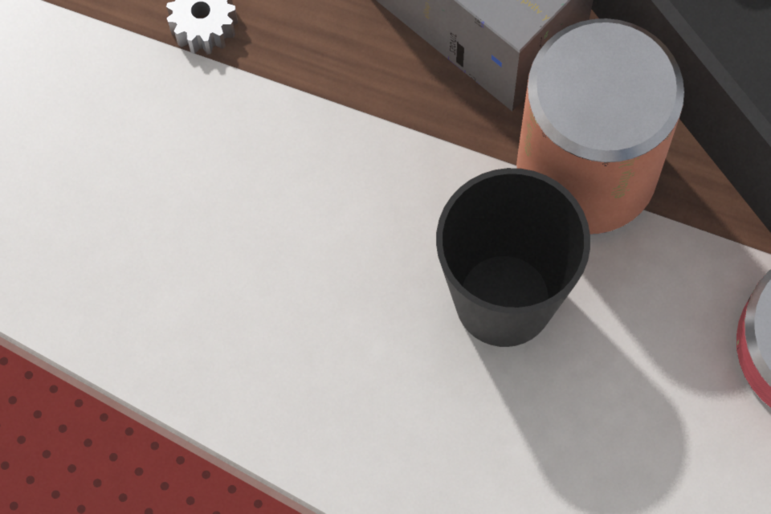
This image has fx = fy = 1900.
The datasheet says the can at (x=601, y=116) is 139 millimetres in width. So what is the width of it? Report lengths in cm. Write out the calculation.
Physical span = 13.9 cm, as given
Answer: 13.9 cm
